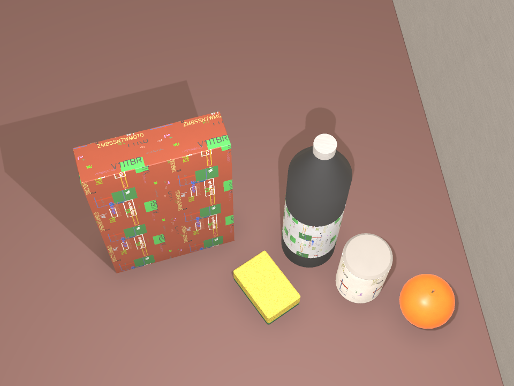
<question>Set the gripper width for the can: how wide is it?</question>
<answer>7 cm.</answer>
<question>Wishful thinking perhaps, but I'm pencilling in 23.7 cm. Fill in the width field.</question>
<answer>7 cm.</answer>
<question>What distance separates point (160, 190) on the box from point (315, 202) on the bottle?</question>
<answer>20.8 cm.</answer>
